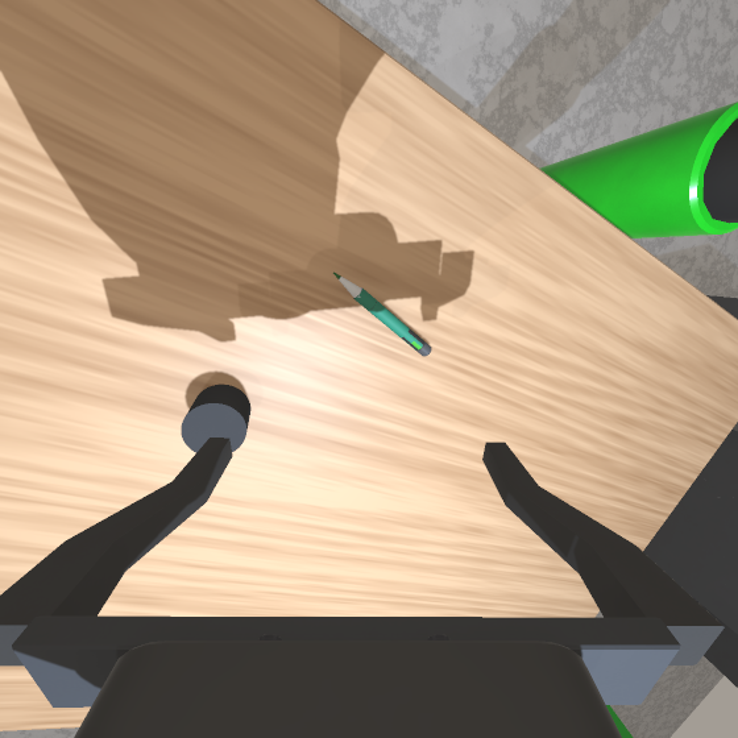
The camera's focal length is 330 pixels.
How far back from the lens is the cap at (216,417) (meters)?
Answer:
Depth: 0.196 metres.
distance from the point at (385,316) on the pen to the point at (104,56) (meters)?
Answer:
Around 0.191 metres.
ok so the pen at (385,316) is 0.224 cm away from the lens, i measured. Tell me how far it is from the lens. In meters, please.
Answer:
That 0.224 cm doesn't fit this picture. I'd estimate 0.224 metres.
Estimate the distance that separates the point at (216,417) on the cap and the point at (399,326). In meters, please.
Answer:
Roughly 0.13 metres in a straight line.
